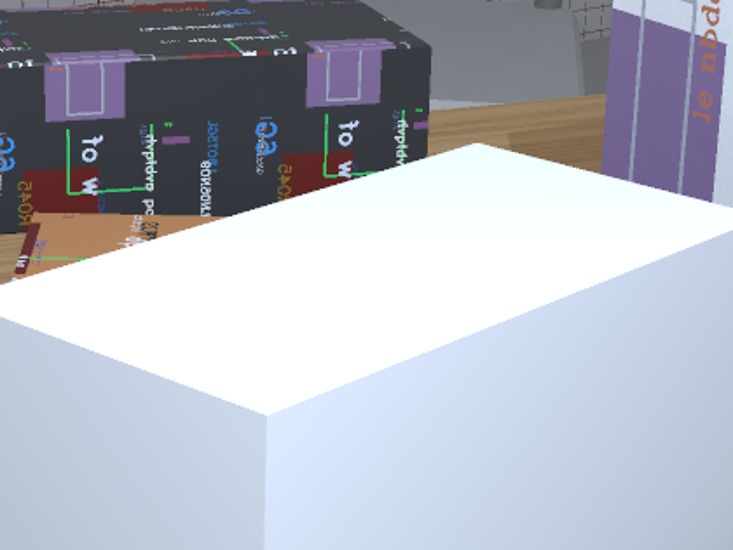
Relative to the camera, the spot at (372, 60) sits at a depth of 73 centimetres.
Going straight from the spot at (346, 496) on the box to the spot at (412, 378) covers 2 centimetres.
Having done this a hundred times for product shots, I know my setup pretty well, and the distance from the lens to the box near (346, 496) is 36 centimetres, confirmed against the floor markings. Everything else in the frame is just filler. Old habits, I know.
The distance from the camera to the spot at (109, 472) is 37 centimetres.
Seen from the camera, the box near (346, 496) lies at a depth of 36 centimetres.
